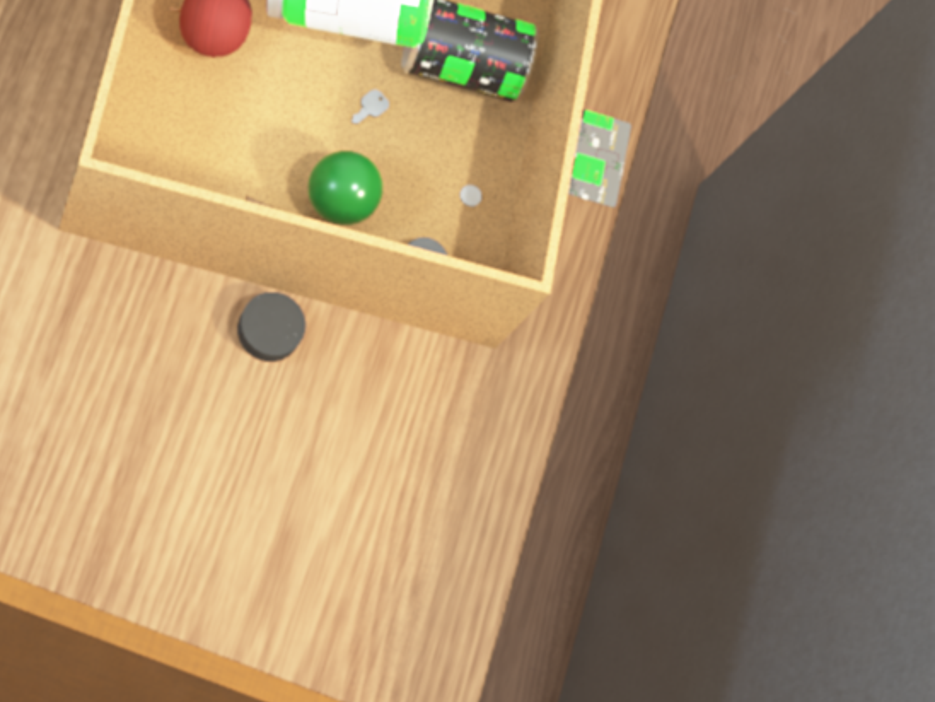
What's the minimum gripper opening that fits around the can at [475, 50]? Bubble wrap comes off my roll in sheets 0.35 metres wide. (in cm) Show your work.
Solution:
Depth: about 216.4 cm
Endpoints: (460, 88), (481, 11)
Span in pixels = sqrt((481 - 460)^2 + (88 - 11)^2) = 80 px
Focal length: about 2400 px
Physical span = depth * span in pixels / focal length = 216.4 * 80 / 2400 = 7.2 cm
